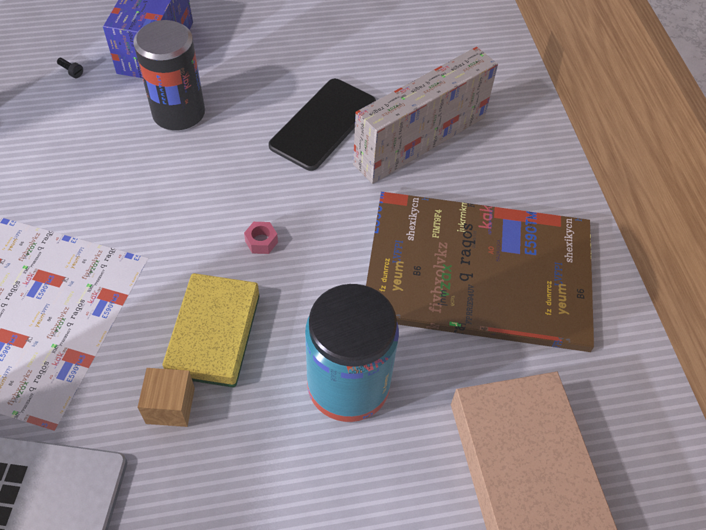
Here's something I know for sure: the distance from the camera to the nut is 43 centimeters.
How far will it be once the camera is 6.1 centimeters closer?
That would be 36.9 centimeters.

